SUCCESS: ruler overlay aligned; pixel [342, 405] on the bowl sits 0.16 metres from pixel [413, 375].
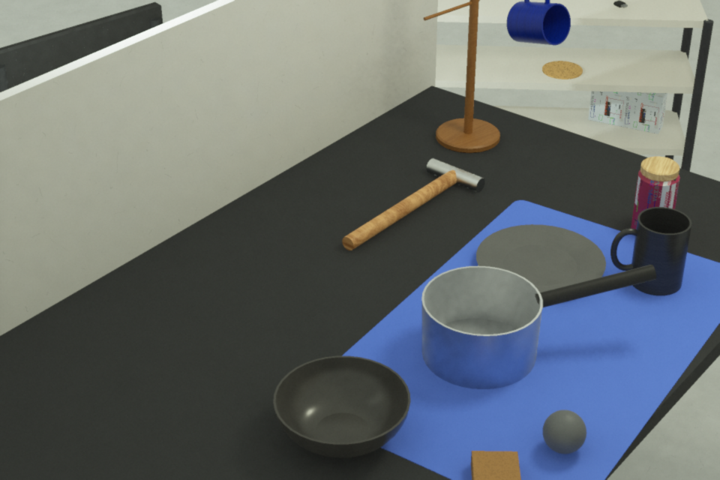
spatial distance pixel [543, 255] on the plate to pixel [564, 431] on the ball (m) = 0.62
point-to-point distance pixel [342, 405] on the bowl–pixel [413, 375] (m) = 0.16
